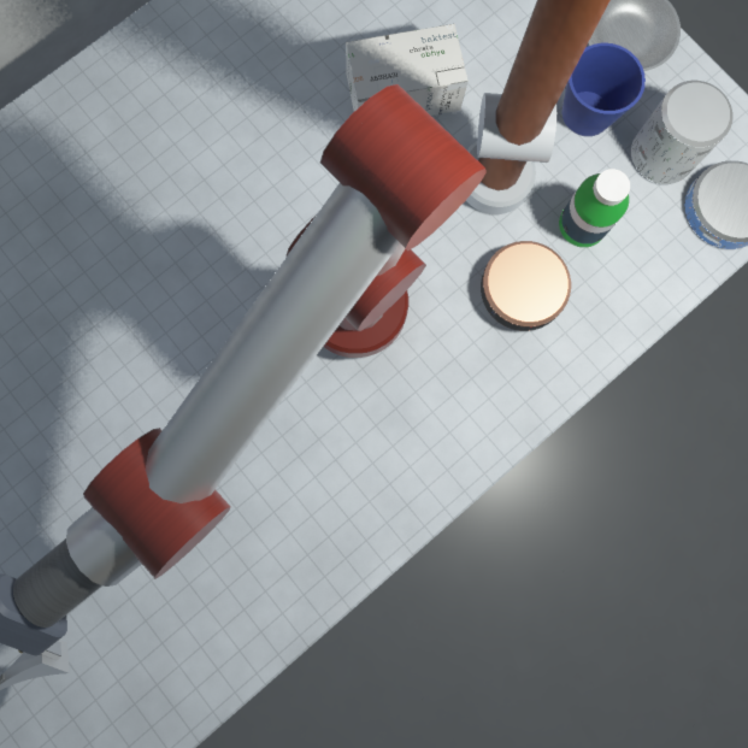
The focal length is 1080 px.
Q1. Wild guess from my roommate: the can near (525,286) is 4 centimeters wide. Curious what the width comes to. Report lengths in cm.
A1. 9 centimeters

